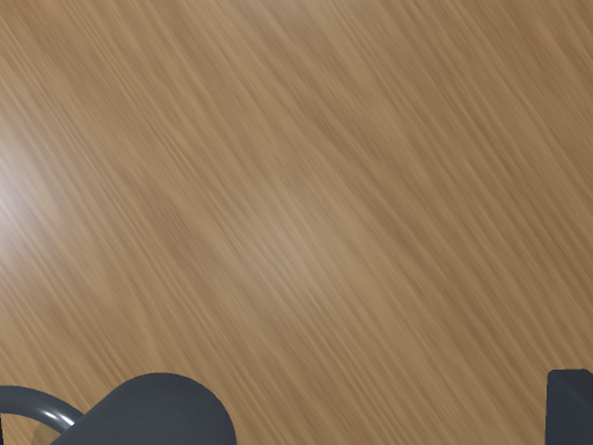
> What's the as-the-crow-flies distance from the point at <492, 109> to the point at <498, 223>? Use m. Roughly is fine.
0.05 m
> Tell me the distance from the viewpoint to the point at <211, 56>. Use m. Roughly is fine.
0.21 m
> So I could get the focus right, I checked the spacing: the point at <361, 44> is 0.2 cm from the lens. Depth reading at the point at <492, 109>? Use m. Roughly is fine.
0.2 m
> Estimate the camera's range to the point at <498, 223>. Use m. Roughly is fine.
0.2 m
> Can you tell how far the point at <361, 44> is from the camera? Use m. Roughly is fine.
That 0.2 cm doesn't fit this picture. I'd estimate 0.2 m.
